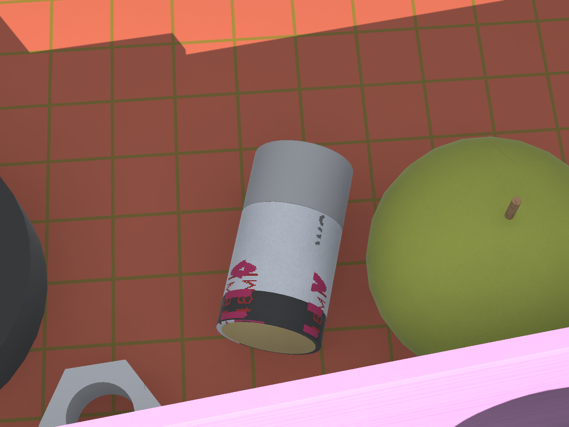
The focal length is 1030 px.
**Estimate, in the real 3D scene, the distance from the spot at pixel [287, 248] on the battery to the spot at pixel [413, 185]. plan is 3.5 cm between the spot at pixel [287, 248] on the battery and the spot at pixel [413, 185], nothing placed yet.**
4.4 cm

